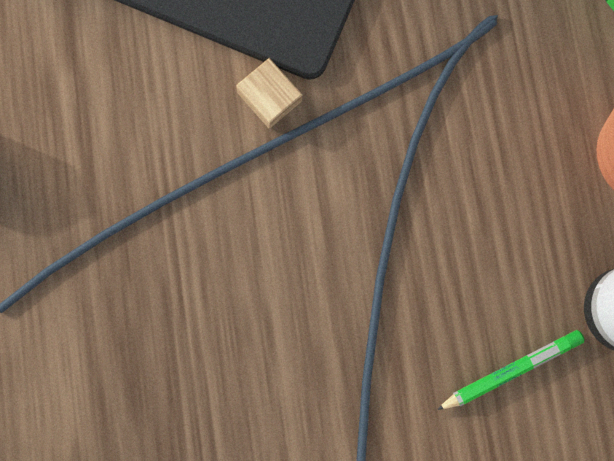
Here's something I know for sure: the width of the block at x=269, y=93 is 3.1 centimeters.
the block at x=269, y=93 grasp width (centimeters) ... 3.1
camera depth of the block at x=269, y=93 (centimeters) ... 63.3
